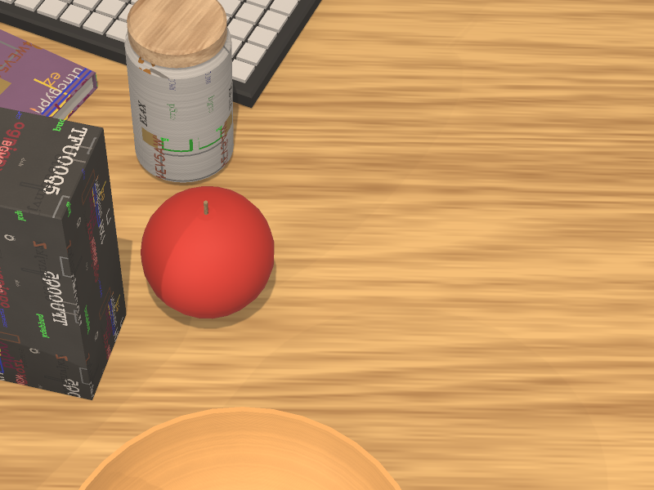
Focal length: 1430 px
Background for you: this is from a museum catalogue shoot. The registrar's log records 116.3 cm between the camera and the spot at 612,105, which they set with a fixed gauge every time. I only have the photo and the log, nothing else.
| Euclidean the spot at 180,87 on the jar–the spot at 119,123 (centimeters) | 13.9 |
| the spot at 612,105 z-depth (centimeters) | 116.3 |
